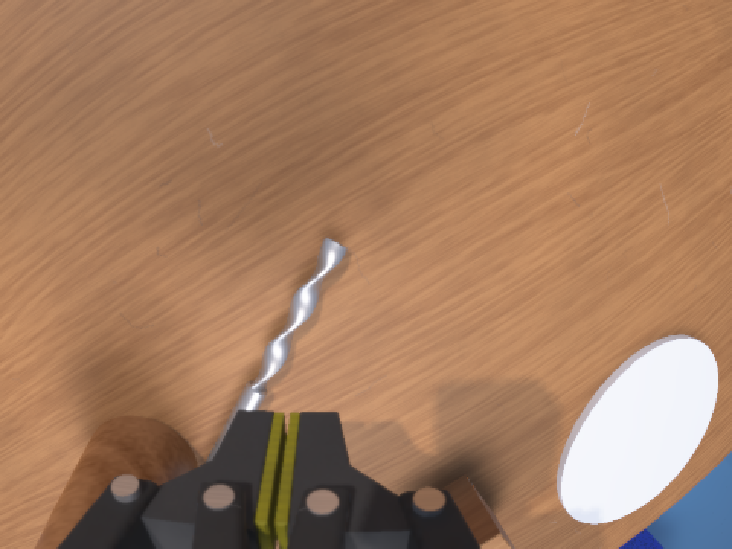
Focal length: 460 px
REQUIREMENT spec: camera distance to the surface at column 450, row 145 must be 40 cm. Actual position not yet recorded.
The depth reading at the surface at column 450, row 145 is 12.7 cm.
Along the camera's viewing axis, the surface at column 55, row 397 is 12.2 cm out.
